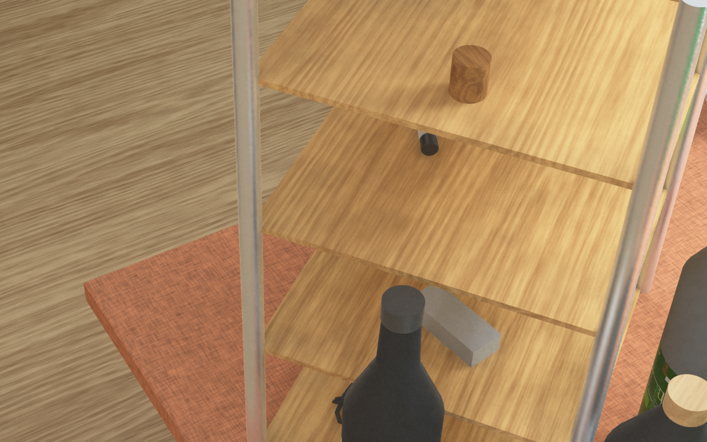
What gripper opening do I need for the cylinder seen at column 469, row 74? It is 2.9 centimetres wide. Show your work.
Physical size = 2.9 cm (from the question)
Answer: 2.9 cm
